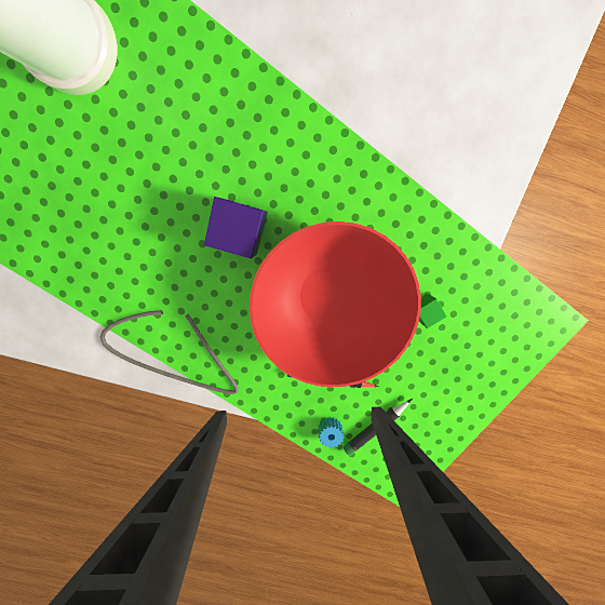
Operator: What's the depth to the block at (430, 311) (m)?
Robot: 0.368 m.
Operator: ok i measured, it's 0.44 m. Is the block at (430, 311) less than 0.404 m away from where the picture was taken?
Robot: Nope.
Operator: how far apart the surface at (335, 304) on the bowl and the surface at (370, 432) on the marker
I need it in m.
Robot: 0.204 m.
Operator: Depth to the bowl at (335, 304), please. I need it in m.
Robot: 0.463 m.
